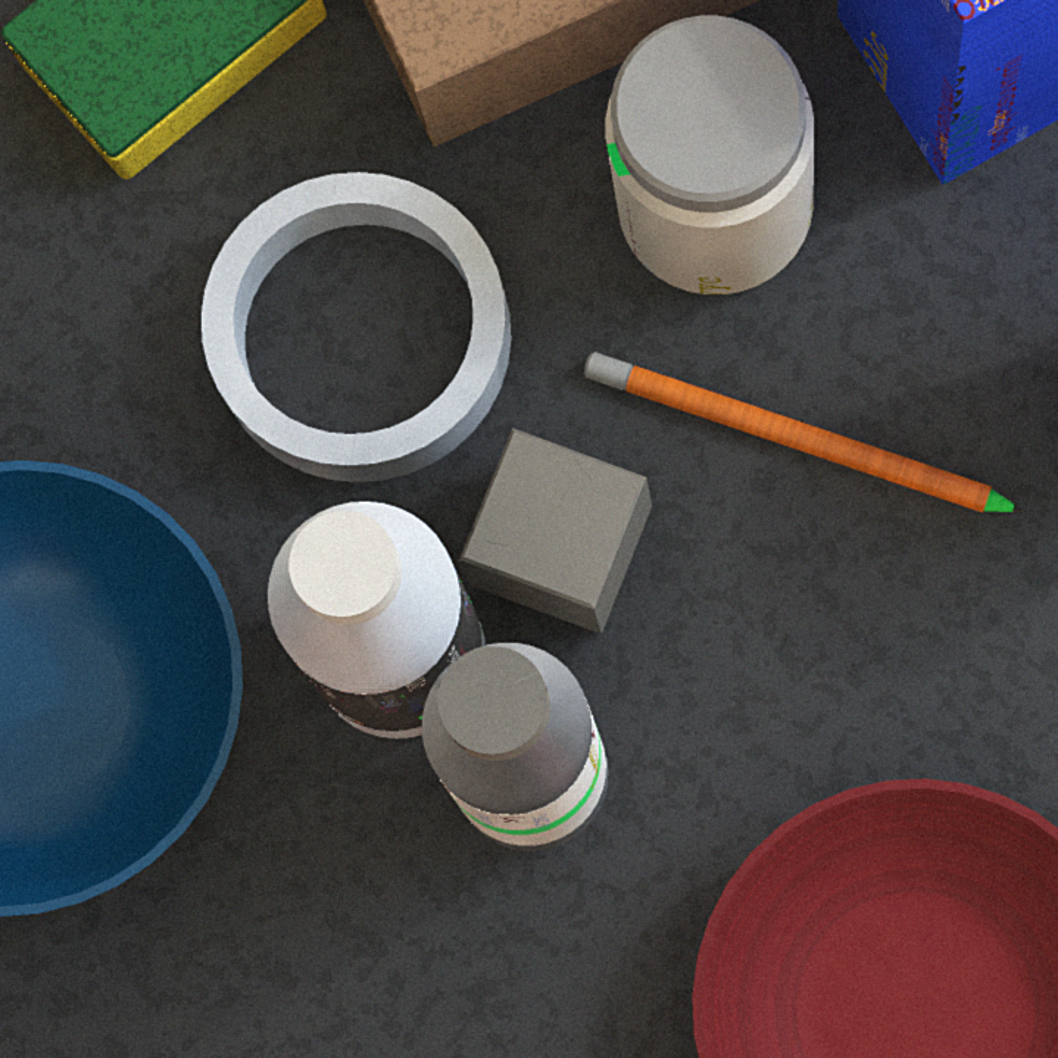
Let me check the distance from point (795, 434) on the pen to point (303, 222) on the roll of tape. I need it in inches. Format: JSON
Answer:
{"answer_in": 6.8}
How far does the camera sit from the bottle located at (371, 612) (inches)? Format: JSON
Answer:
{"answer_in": 39.2}
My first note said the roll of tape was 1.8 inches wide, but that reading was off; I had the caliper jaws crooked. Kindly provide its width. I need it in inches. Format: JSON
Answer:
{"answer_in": 3.7}
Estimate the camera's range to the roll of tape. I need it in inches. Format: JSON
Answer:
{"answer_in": 45.1}
